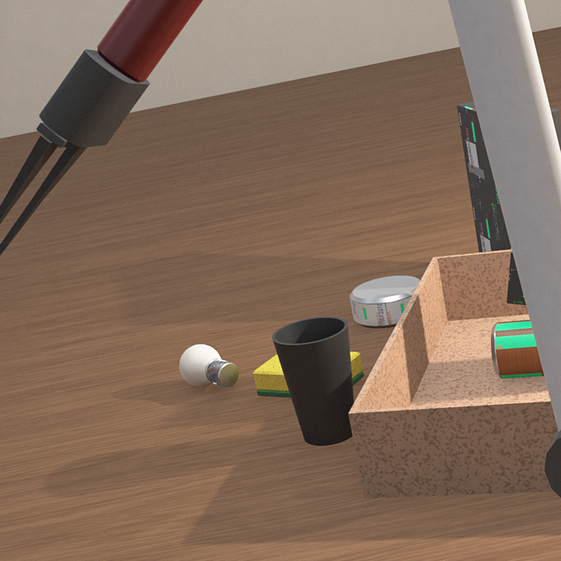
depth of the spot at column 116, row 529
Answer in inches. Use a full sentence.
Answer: Along the camera's viewing axis, the spot at column 116, row 529 is 41 inches out.
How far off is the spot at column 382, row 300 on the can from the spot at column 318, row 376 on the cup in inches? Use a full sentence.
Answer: The distance from the spot at column 318, row 376 on the cup to the spot at column 382, row 300 on the can is 11.8 inches.
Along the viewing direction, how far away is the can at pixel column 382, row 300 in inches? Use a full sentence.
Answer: Seen from the camera, the can at pixel column 382, row 300 lies at a depth of 54.2 inches.
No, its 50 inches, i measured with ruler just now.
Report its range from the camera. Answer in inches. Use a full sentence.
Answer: The distance between the lens and the can at pixel column 382, row 300 is 50 inches.
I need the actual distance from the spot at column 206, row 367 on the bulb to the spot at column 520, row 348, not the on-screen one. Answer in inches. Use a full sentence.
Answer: The 3D distance between the spot at column 206, row 367 on the bulb and the spot at column 520, row 348 comes to 11.9 inches.
